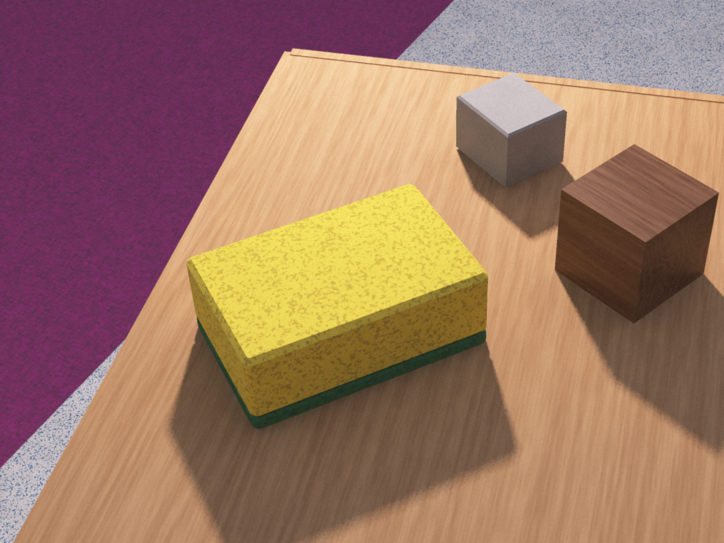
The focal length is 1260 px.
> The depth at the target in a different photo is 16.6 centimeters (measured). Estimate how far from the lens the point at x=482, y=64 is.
152.7 centimeters
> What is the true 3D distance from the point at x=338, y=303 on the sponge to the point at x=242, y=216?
10.8 centimeters
